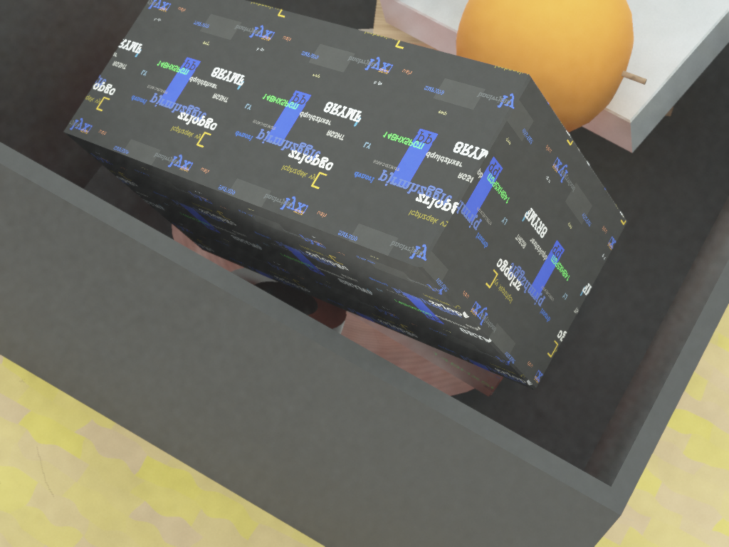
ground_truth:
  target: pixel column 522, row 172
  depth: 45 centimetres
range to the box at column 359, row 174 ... 45 centimetres.
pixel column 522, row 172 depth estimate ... 45 centimetres.
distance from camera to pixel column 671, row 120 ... 77 centimetres.
